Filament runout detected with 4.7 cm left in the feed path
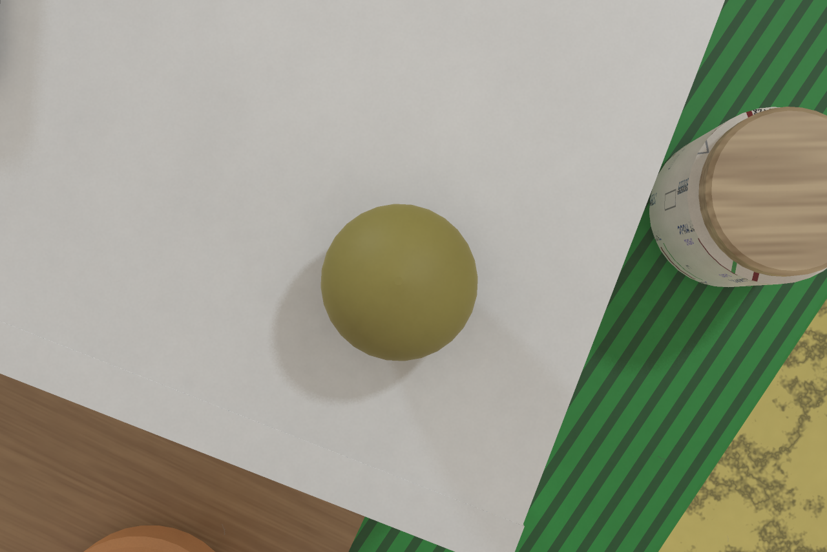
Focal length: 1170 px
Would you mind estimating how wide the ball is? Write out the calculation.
Depth ≈ 28.8 cm
Edges: (324, 261), (473, 303)
Size in the image = √((473 − 324)² + (303 − 261)²) = 155 px
Physical size = depth × size in the image ÷ focal length = 28.8 × 155 ÷ 1170 = 3.8 cm
